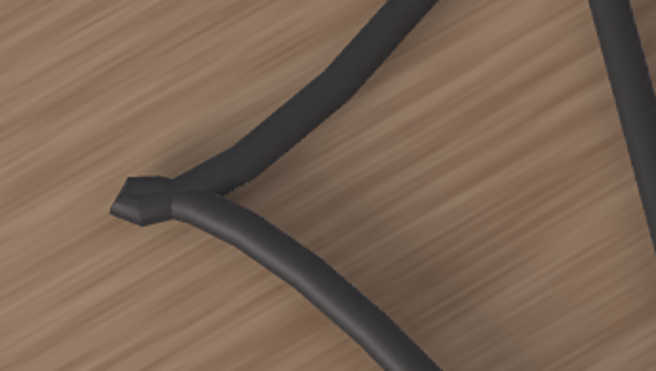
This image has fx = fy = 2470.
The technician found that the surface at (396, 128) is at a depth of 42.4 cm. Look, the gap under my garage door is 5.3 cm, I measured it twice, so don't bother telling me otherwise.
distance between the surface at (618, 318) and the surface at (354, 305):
4.4 cm
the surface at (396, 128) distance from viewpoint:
42.4 cm
